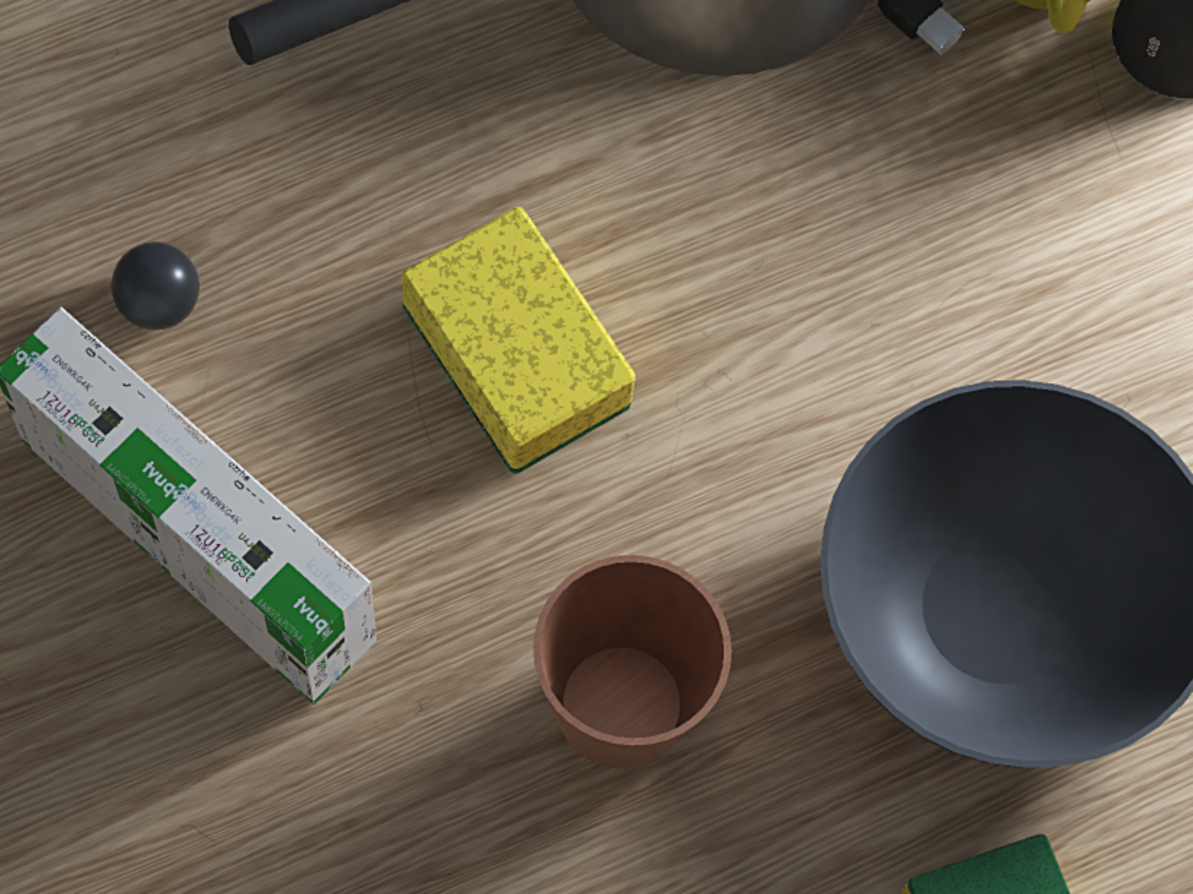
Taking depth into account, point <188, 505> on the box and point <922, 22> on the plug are 1.4ft apart.
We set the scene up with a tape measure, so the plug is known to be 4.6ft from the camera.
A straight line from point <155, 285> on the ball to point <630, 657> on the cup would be 0.9ft long.
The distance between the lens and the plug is 4.6ft.
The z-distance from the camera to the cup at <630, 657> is 4.3ft.
